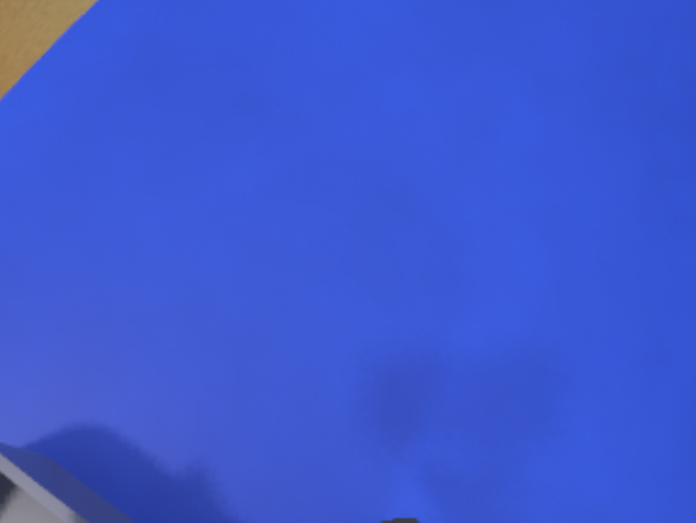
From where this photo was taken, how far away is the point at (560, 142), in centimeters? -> Roughly 29.1cm from the viewpoint.
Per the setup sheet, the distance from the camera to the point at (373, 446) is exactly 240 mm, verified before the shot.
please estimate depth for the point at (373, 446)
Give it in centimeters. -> 24cm from the camera.
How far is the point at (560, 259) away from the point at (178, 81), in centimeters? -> Straight line: 16.2cm.
